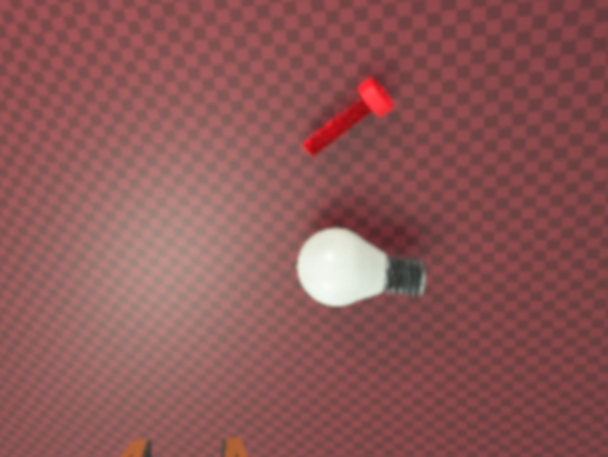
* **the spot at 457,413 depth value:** 52 centimeters.
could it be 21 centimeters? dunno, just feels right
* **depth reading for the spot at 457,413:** 52 centimeters.
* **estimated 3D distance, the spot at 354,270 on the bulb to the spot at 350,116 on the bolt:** 10 centimeters.
